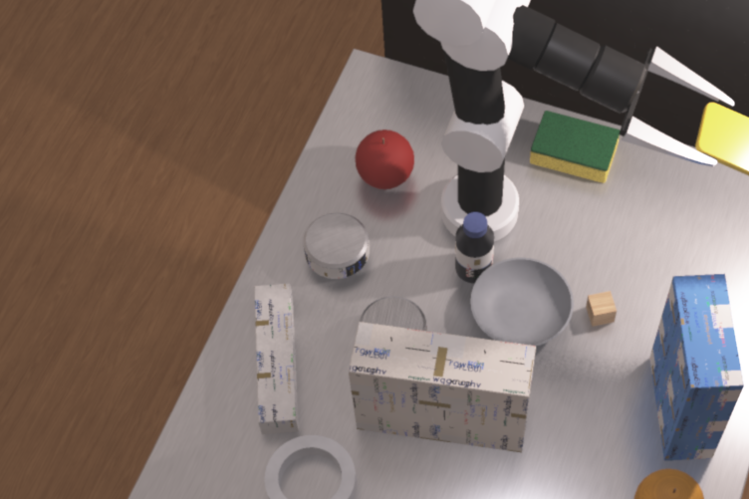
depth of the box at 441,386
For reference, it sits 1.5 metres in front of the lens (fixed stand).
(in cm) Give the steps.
Distance from the camera = 150.0 cm, as given
Answer: 150.0 cm
